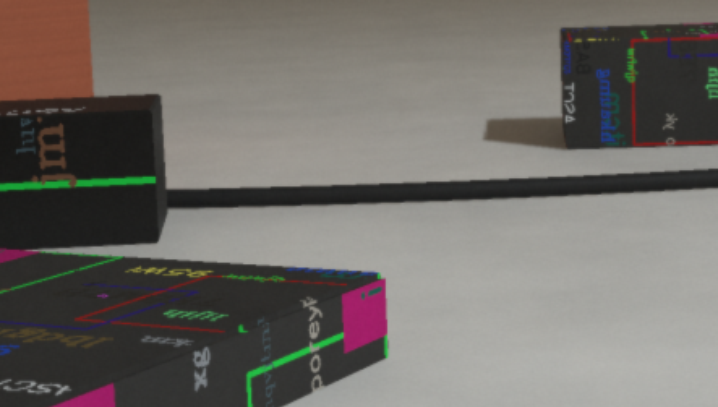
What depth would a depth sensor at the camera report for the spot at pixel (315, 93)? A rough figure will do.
91 centimeters
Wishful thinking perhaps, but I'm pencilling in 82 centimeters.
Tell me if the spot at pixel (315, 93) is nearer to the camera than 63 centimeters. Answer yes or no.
no
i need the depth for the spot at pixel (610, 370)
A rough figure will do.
32 centimeters
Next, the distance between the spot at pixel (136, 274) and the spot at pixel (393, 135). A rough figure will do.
37 centimeters
